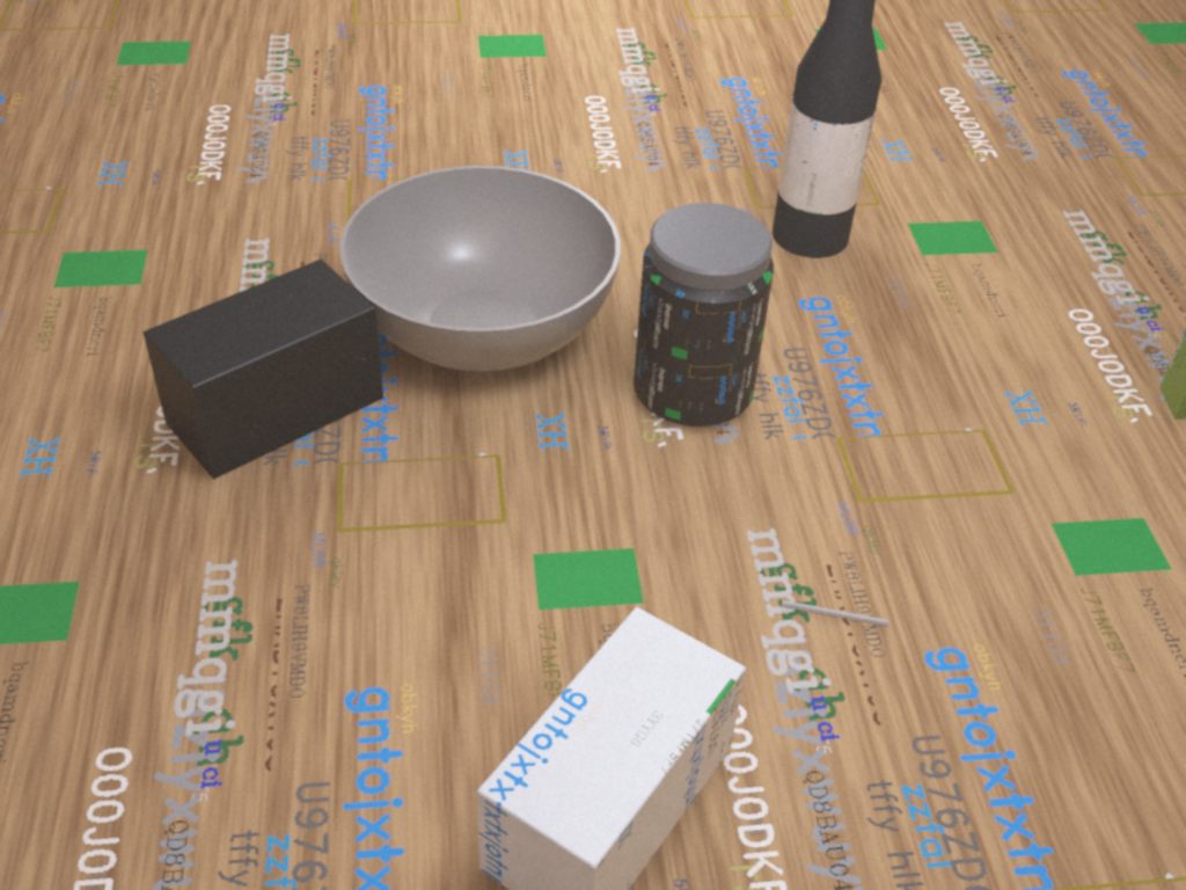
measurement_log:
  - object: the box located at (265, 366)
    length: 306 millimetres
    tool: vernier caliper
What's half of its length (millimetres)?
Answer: 153
